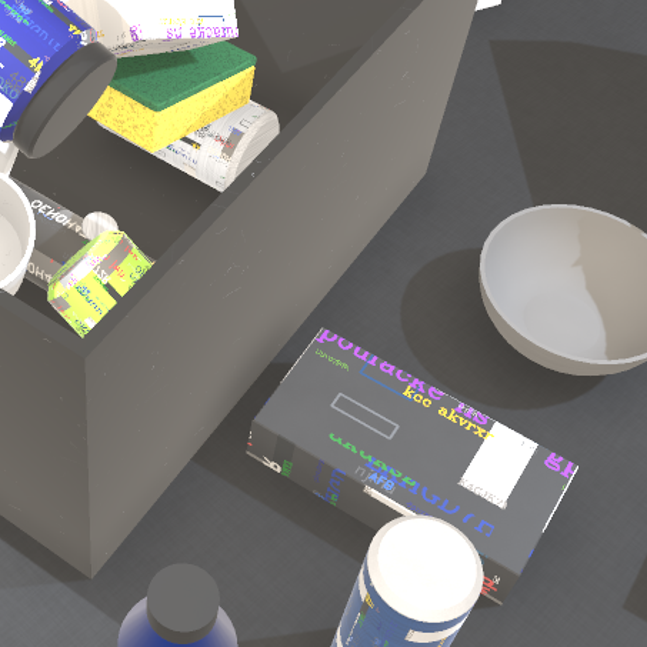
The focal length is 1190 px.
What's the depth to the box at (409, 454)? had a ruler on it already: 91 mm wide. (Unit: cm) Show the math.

Real size ≈ 9.1 cm (as stated)
Edge pixels: (369, 526), (446, 396)
Size in the image = √((446 − 369)² + (526 − 396)²) = 151 px
Depth = focal length × real size / size in the image = 1190 × 9.1 / 151 = 71.7 cm
